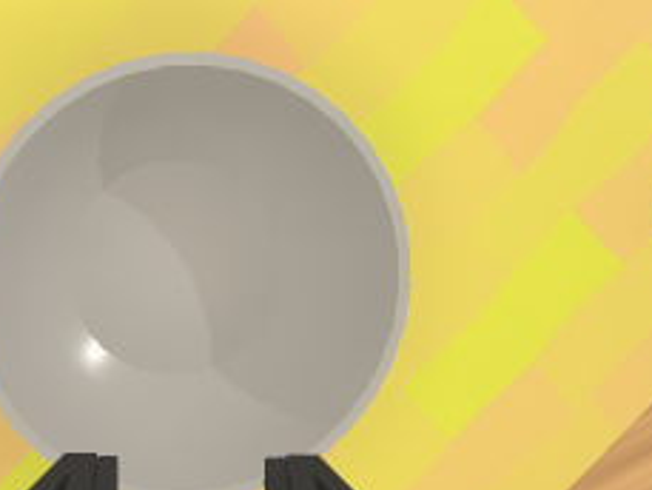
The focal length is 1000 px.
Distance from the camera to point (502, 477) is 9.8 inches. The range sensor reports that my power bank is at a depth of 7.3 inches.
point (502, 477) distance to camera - 9.8 inches.
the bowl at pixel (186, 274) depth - 8.5 inches.
